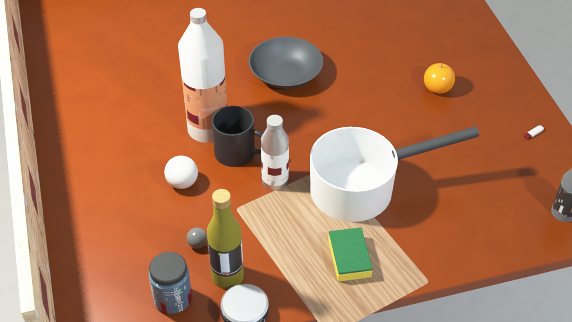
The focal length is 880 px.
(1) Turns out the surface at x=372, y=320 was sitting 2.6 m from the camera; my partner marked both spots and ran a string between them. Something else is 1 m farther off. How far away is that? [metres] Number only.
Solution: 3.6
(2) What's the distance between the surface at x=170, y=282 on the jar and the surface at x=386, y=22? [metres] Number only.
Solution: 0.94
